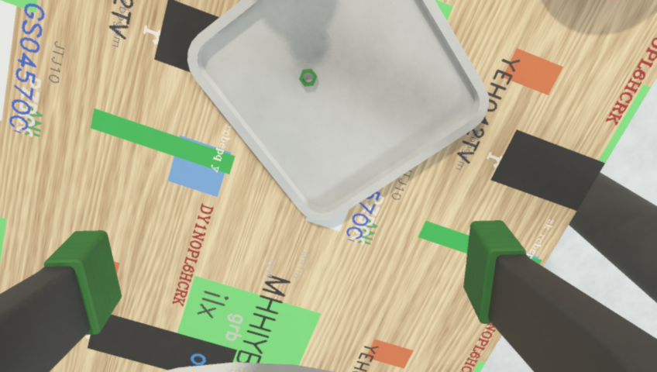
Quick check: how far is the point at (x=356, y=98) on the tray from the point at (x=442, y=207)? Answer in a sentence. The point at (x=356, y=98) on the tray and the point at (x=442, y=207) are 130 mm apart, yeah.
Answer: That's given as 130 mm.
